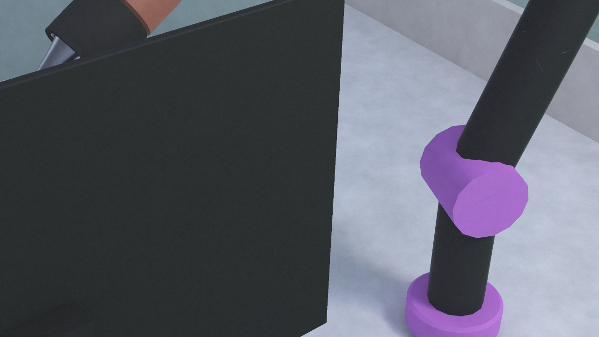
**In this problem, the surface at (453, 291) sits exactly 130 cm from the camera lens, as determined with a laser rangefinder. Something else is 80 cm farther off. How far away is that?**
That would be 210 cm.

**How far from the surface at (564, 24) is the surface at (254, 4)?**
It comes to 262.6 cm.

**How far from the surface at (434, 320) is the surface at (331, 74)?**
48.8 cm

